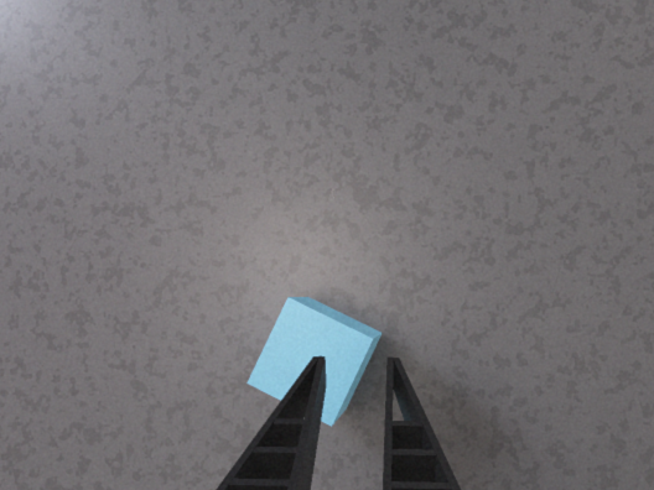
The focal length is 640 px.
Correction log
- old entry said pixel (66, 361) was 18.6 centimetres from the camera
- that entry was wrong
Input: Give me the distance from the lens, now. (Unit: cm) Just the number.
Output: 25.3
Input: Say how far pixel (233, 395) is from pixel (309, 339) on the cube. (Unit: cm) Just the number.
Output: 5.2
